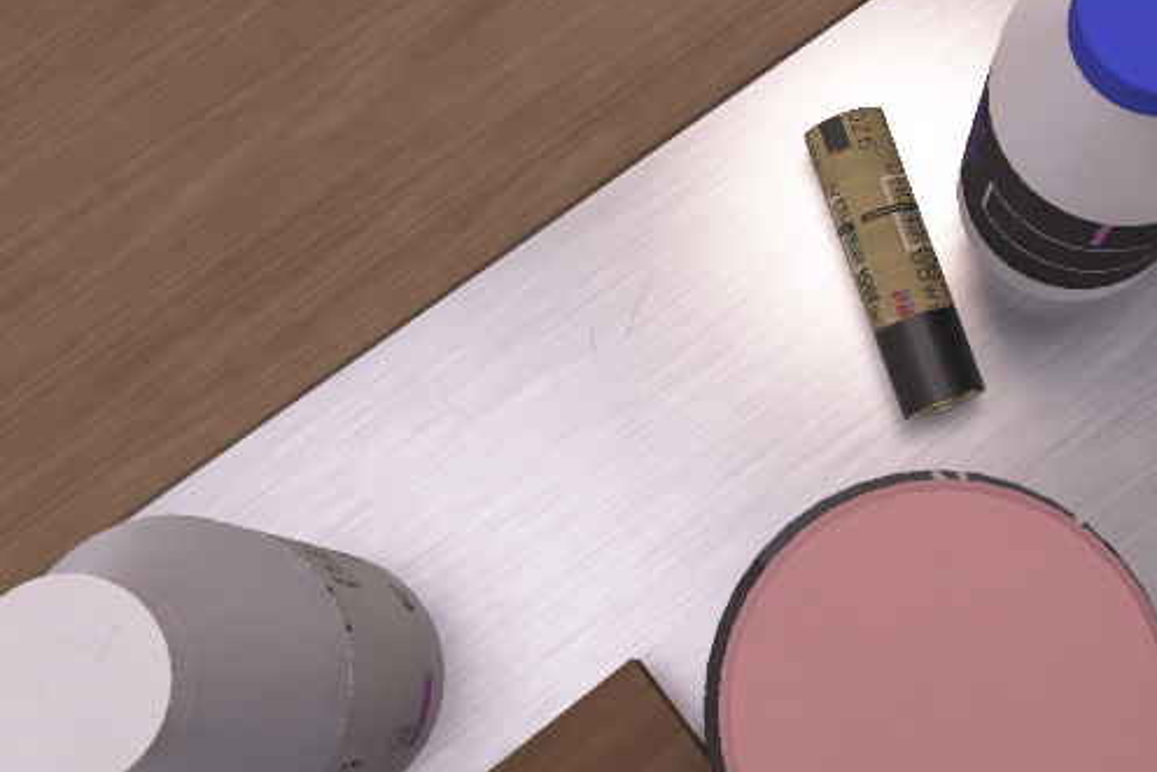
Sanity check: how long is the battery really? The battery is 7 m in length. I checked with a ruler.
I think there's been a mix-up: it looks like 7 centimetres, not 7 m.

